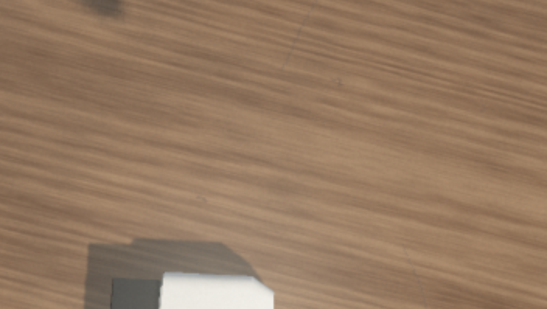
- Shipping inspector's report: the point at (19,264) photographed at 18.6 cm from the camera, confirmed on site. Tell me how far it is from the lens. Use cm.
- 18.6 cm
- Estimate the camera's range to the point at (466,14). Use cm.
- 19.9 cm
